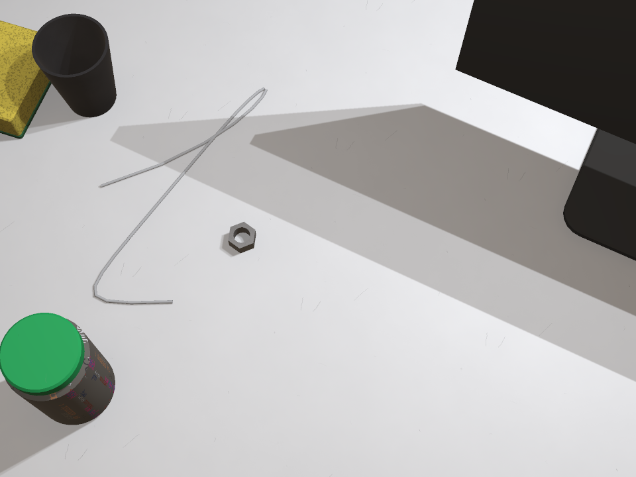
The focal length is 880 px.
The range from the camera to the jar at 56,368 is 71.8 cm.
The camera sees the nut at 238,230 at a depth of 89.9 cm.
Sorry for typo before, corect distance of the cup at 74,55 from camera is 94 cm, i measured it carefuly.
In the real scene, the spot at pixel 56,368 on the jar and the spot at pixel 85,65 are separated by 38.1 cm, point to point.
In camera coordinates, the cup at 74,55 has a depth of 94 cm.
